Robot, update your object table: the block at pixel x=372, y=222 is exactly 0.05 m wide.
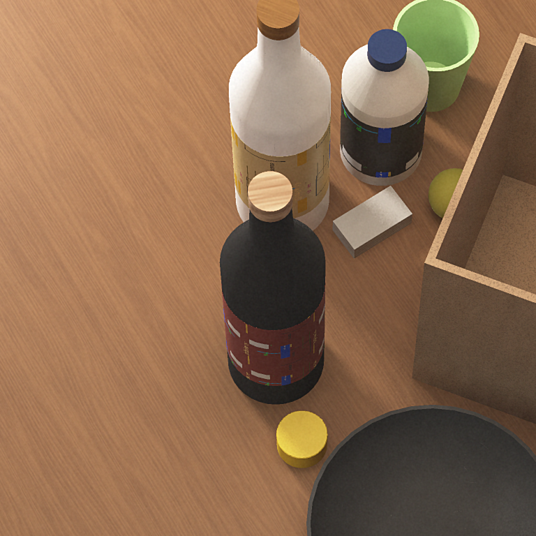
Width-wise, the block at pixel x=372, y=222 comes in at 0.05 m.
